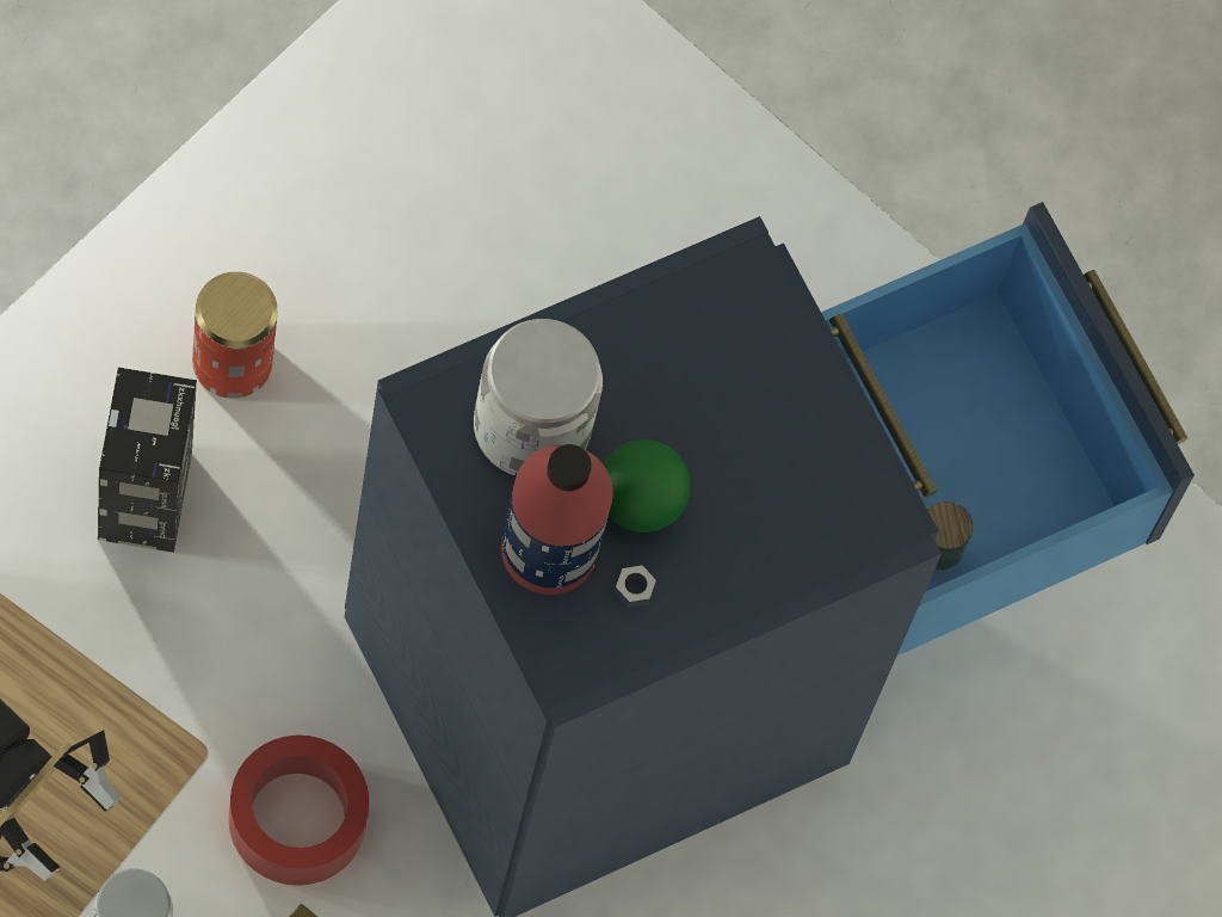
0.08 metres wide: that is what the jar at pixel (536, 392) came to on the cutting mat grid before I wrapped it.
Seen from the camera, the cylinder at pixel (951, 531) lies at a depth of 4.15 metres.
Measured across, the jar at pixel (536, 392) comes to 0.08 metres.
